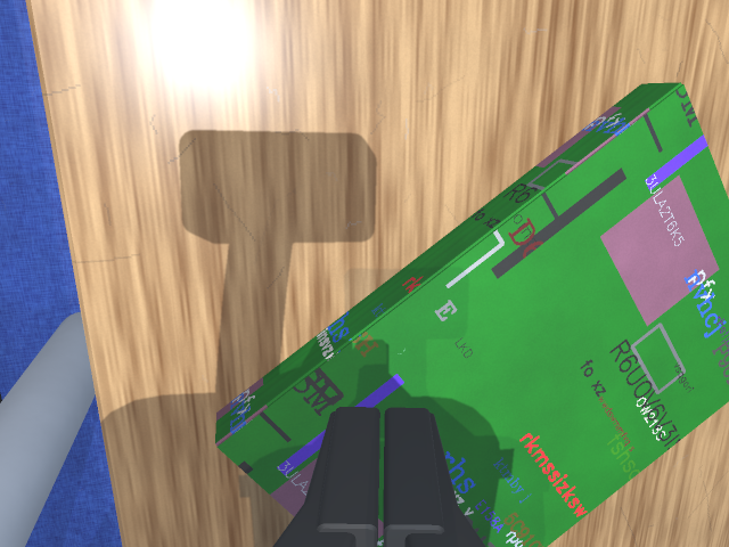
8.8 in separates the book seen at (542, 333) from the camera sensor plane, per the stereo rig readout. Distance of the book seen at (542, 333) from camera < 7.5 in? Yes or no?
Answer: no
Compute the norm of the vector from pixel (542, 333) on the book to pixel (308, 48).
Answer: 5.6 in
